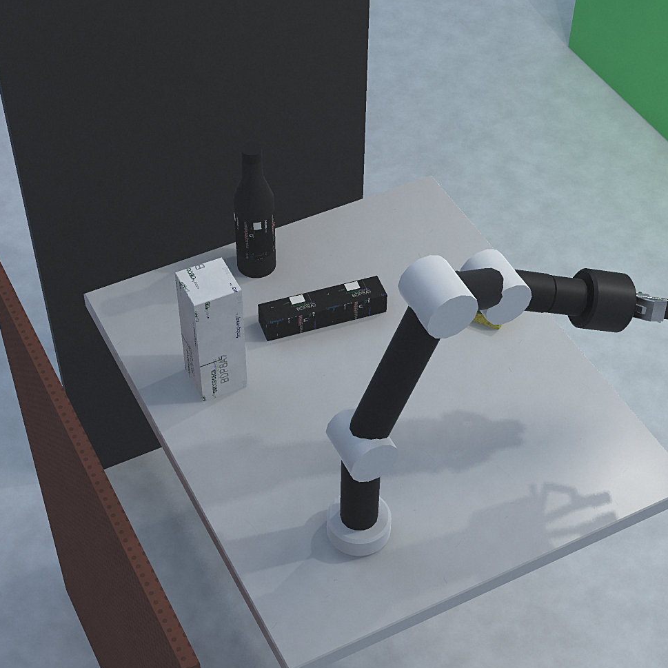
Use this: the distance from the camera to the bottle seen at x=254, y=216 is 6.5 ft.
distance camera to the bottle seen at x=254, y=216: 6.5 ft
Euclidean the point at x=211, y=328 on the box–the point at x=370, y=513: 1.1 ft
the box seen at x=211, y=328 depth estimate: 5.9 ft
